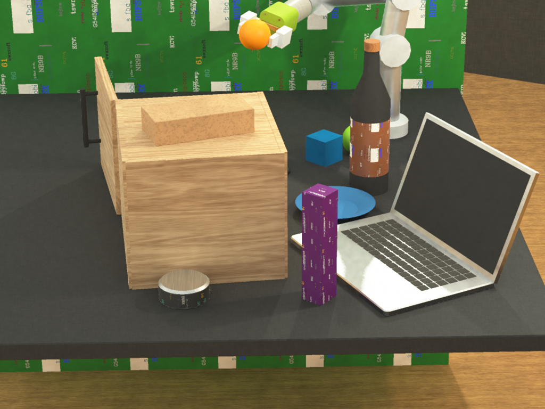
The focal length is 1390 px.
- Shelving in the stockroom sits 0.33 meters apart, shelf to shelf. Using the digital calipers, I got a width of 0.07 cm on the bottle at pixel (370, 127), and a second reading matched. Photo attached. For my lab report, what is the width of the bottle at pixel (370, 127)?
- That 0.07 cm doesn't fit this picture. I'd estimate 0.07 meters.
